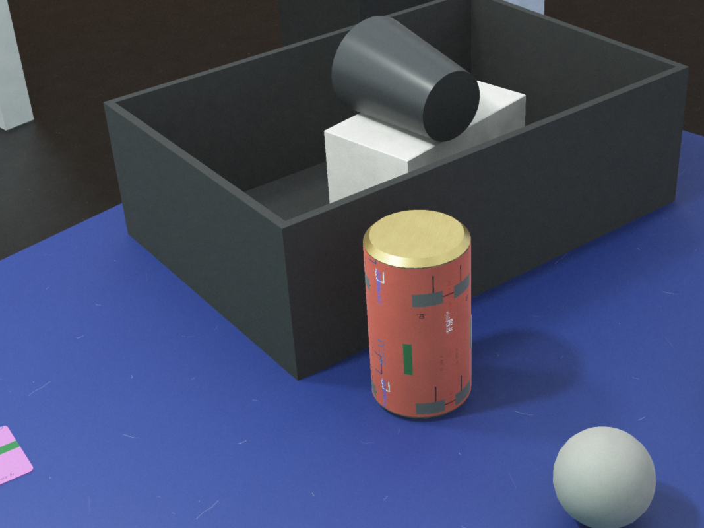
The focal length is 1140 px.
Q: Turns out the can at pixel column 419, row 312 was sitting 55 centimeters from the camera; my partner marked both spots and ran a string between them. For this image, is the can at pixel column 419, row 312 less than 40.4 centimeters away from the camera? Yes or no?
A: no
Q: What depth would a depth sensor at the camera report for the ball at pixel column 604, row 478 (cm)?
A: Depth: 49 centimeters.
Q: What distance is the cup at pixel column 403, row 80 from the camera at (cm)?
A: The camera is 69.3 centimeters from the cup at pixel column 403, row 80.
